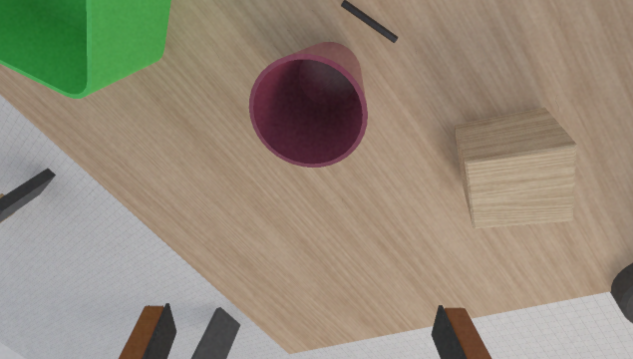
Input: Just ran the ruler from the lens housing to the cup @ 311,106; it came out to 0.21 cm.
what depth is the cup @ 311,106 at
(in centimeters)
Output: Roughly 27.9 cm. The 0.21 cm figure must have the wrong number or unit.
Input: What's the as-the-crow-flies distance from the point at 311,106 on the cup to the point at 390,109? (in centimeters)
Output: 6.4 cm
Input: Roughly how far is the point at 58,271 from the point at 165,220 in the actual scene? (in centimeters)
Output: 225.1 cm
